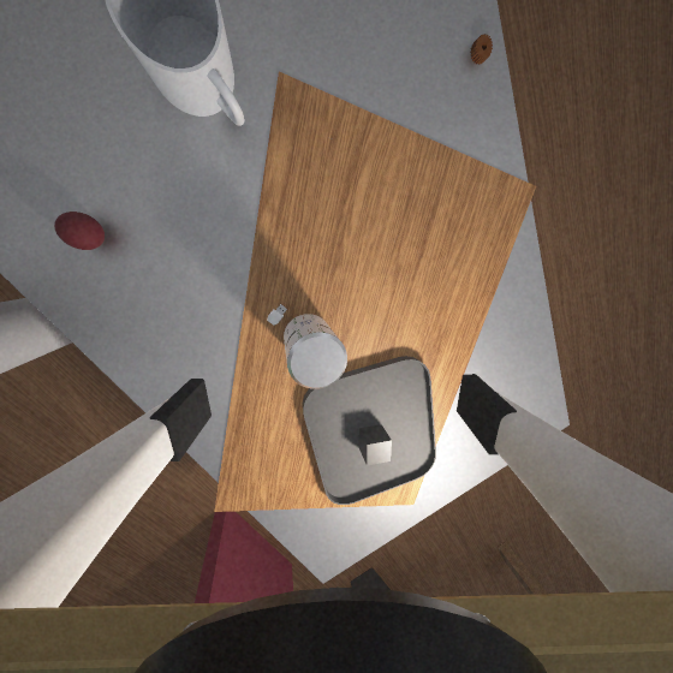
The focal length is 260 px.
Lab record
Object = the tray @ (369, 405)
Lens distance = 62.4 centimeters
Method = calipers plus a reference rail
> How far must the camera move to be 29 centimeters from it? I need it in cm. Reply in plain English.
That comes to 33.4 centimeters.
